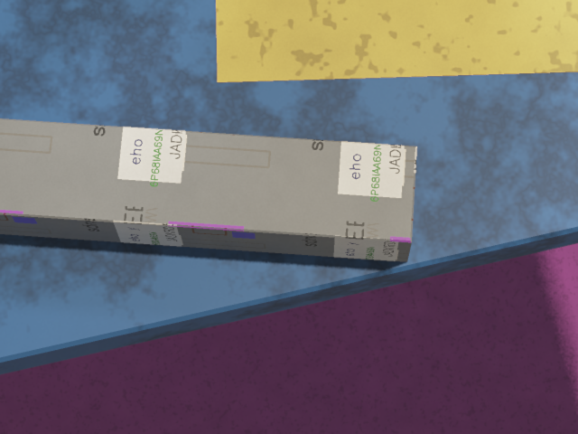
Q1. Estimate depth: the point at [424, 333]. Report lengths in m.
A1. roughly 1.569 meters

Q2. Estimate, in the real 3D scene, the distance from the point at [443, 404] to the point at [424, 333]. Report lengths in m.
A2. roughly 0.066 meters

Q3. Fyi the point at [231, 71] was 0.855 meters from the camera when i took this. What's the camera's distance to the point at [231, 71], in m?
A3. 0.855 meters

